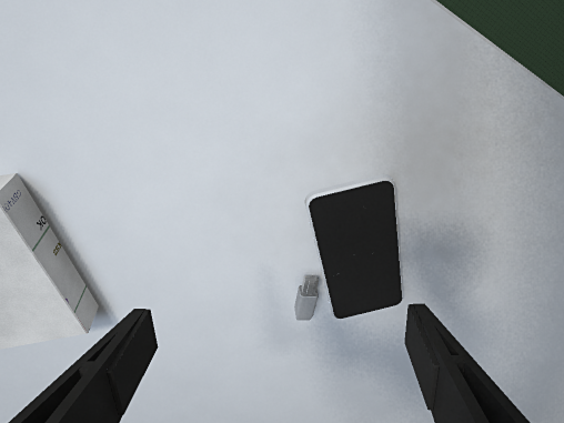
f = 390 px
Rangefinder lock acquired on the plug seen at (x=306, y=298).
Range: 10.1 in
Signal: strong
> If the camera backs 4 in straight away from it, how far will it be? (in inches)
14.1 in
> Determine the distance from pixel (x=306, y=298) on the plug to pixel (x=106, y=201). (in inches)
about 5.2 in
